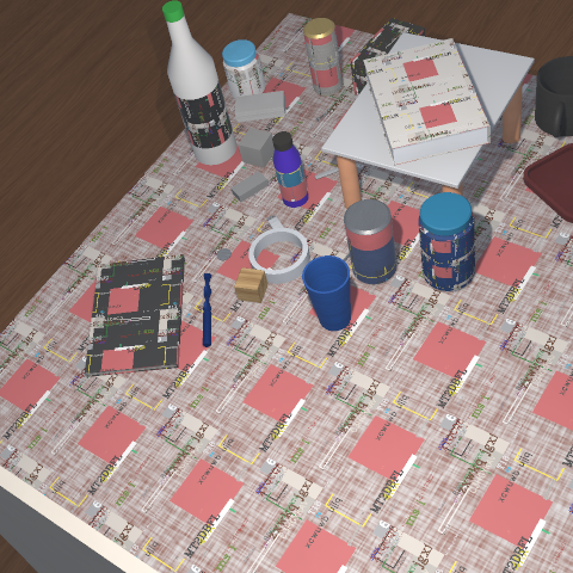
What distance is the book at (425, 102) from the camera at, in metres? 1.36
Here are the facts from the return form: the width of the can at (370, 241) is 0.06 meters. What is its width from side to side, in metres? 0.06
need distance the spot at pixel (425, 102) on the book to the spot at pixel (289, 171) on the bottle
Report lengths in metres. 0.22
